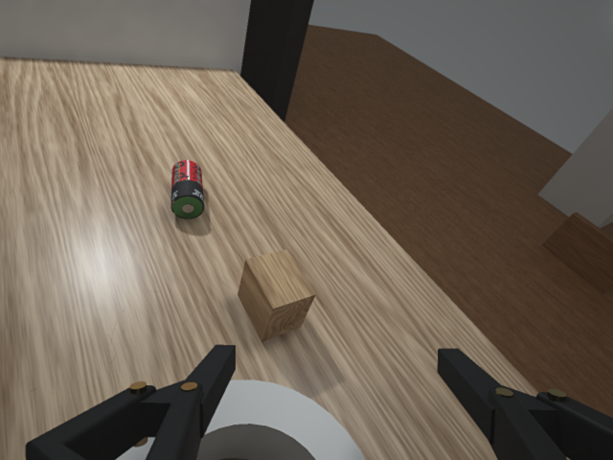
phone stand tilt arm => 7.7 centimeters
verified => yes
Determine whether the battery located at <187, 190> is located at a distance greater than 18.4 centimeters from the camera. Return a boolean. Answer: true
